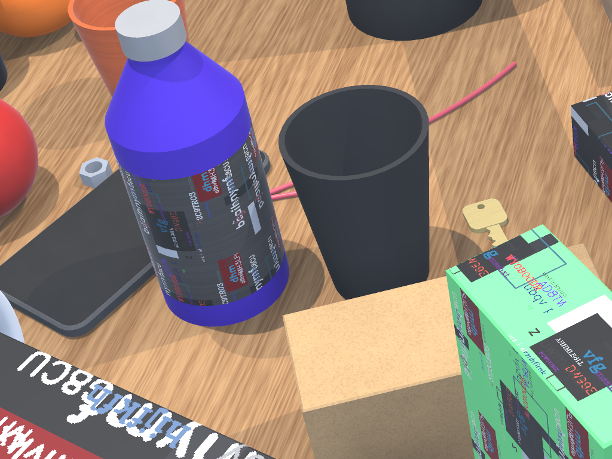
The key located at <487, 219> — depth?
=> 0.723 m
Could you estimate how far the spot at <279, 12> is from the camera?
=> 0.912 m
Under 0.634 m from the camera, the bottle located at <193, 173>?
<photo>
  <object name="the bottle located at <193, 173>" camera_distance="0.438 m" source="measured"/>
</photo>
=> yes
